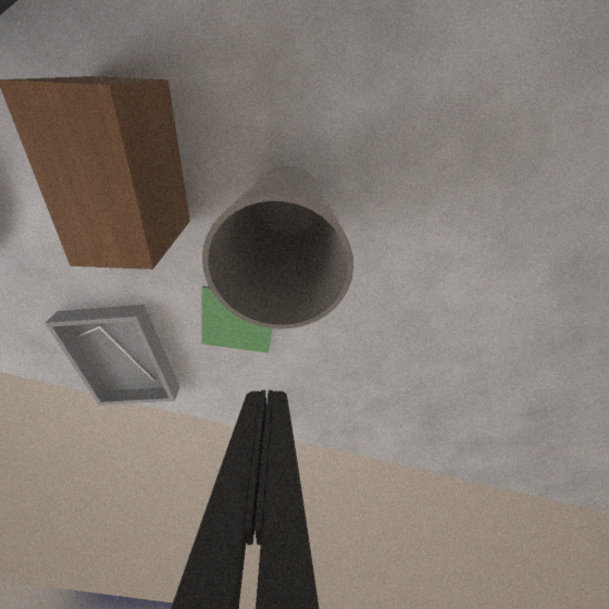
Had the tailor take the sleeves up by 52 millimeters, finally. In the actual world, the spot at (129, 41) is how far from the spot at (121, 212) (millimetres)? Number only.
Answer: 113
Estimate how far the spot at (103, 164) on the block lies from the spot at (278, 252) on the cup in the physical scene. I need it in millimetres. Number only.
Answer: 120
